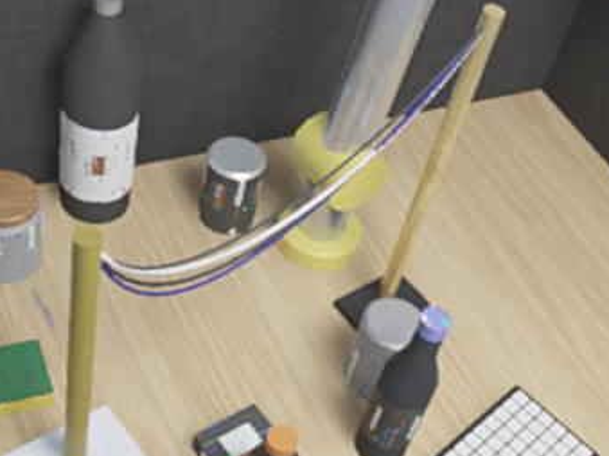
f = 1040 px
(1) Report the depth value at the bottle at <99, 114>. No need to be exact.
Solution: 119cm
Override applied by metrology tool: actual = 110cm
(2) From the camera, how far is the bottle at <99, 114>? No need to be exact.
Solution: 110cm
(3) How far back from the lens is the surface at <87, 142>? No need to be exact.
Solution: 113cm
